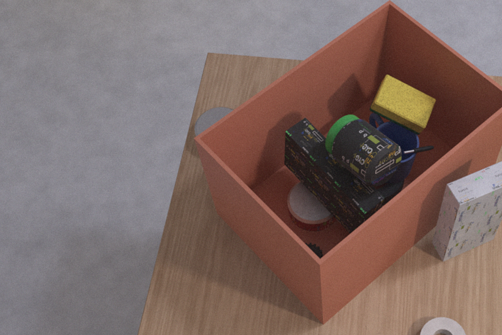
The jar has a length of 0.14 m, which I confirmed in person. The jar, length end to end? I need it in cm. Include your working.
Physical span = 14.0 cm (from the question)
Answer: 14.0 cm
